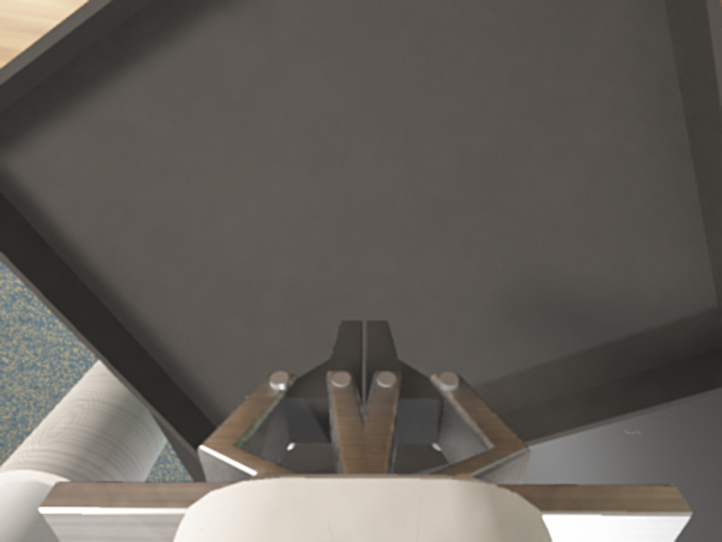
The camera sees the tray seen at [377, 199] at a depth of 19 centimetres.
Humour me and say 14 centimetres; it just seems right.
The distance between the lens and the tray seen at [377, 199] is 19 centimetres.
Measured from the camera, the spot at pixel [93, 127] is 18 centimetres away.
